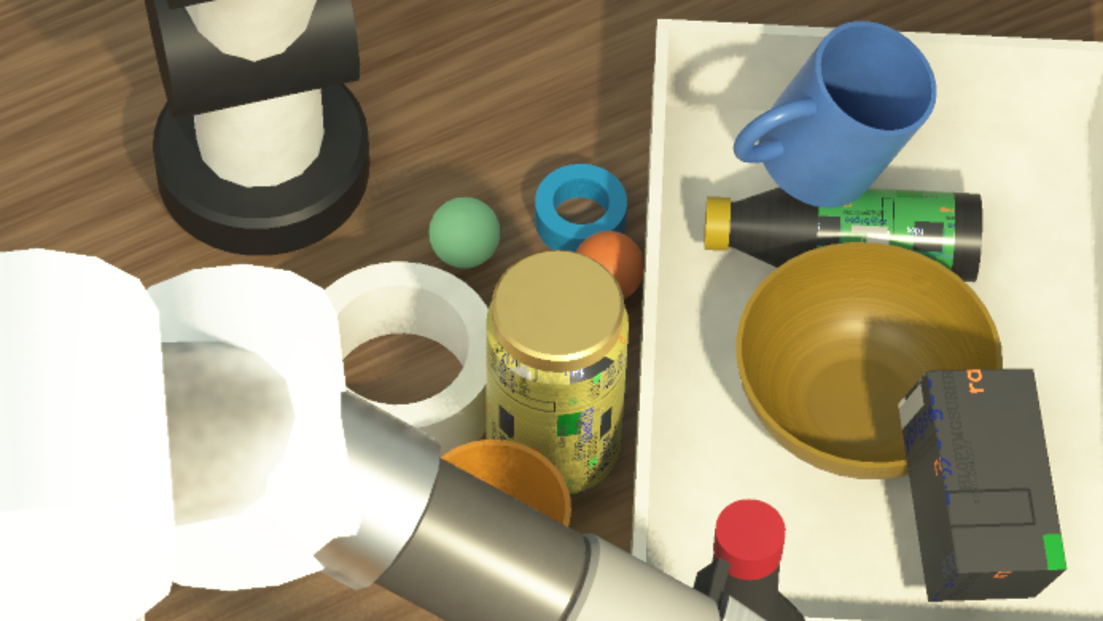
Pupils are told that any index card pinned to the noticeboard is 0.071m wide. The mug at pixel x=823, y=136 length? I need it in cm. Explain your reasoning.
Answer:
Depth ≈ 173.4 cm
Edge pixels: (780, 186), (910, 41)
Span in pixels = sqrt((910 - 780)^2 + (186 - 41)^2) = 195 px
Focal length ≈ 3200 px
Physical span = depth * span in pixels / focal length = 173.4 * 195 / 3200 = 10.6 cm
